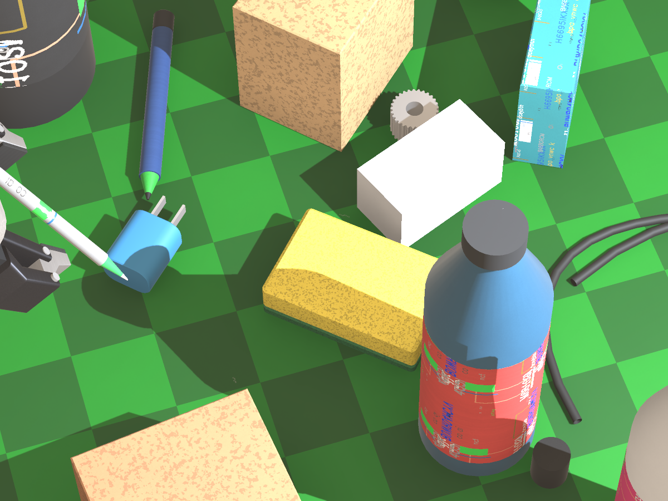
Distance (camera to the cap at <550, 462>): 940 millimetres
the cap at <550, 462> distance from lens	940 millimetres
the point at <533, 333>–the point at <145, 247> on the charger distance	213 millimetres
